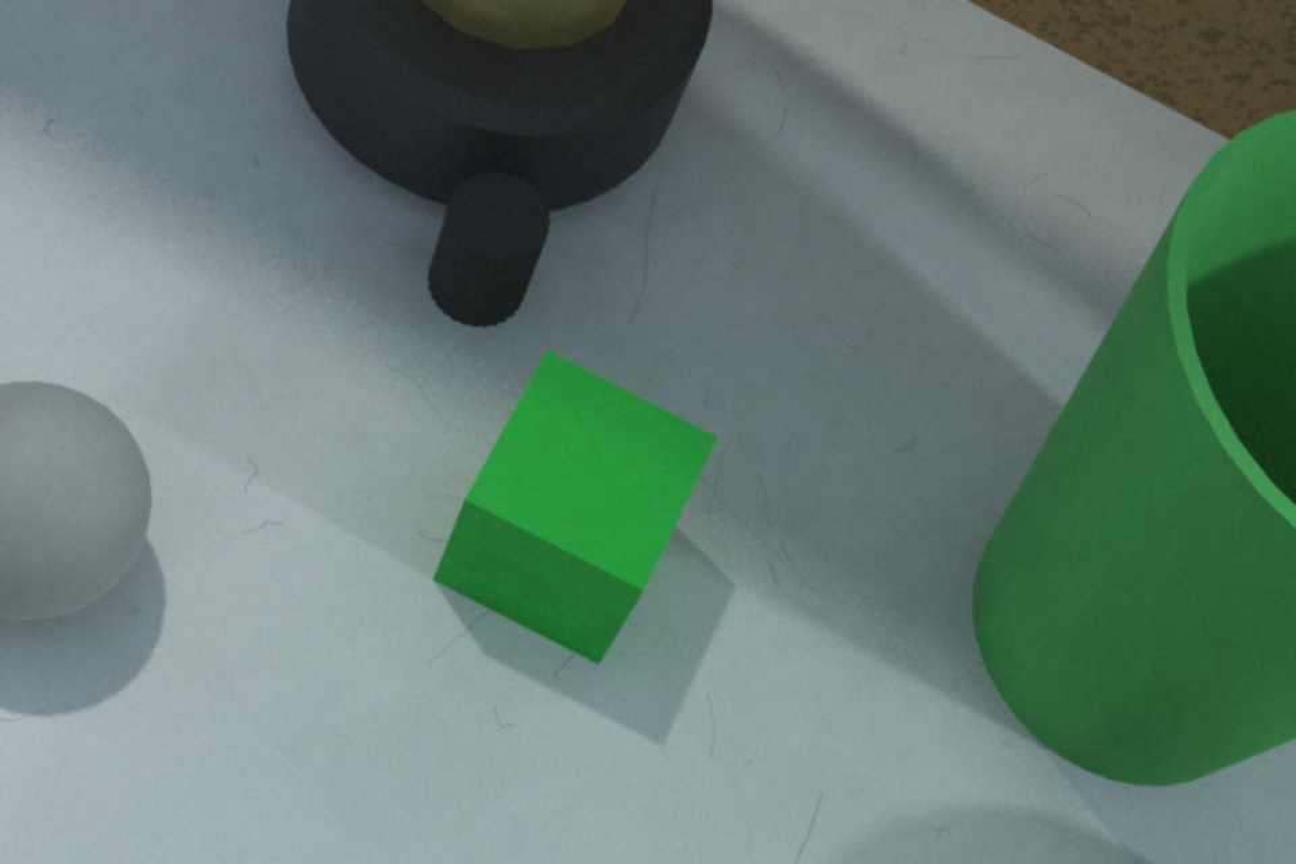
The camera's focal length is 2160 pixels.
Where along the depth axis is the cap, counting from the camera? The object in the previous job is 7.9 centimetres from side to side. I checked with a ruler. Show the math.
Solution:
Real span ≈ 1.9 cm
Opposite edges: (440, 232), (535, 267)
Span in pixels = √((535 − 440)² + (267 − 232)²) = 101 px
Distance = focal length × real span / span in pixels = 2160 × 1.9 / 101 = 40.6 cm
